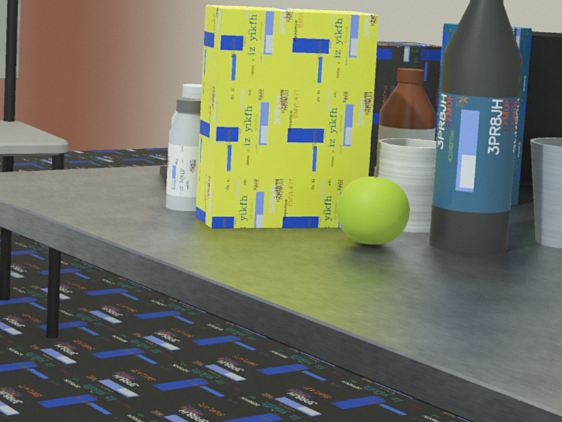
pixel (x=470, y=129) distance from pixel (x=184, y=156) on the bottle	0.3 m
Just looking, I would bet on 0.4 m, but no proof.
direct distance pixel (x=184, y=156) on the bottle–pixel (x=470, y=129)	0.3 m
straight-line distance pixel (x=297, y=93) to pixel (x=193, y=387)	1.7 m
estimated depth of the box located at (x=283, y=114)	1.5 m
